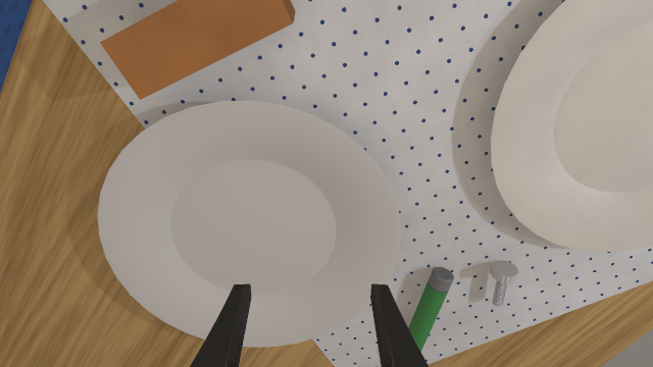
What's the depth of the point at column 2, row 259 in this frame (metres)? Roughly 0.33 metres
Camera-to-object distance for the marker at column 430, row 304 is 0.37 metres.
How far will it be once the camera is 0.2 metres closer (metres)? 0.17 metres
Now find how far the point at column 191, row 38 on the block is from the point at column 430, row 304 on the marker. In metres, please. Roughly 0.27 metres
